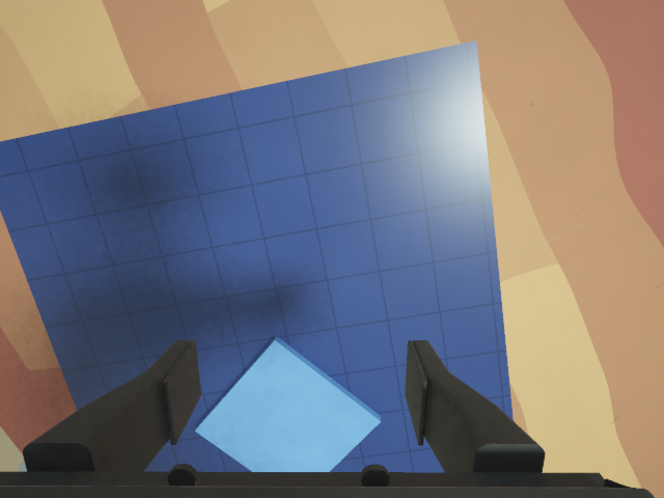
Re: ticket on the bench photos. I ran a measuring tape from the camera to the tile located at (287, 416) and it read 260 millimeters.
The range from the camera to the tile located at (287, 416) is 260 millimeters.
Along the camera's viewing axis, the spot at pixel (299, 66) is 215 millimeters out.
